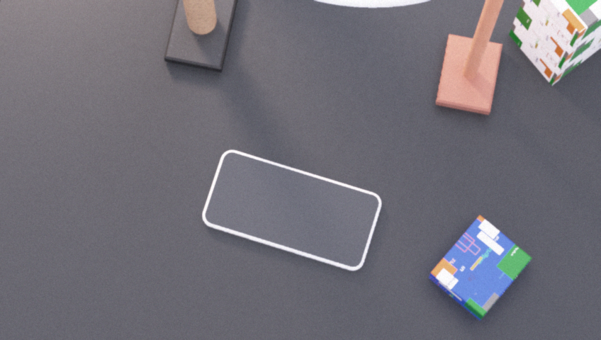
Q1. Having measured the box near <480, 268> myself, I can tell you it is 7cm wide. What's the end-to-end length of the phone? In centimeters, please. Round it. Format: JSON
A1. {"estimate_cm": 15}

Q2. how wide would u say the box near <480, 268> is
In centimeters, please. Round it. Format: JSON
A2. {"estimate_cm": 7}

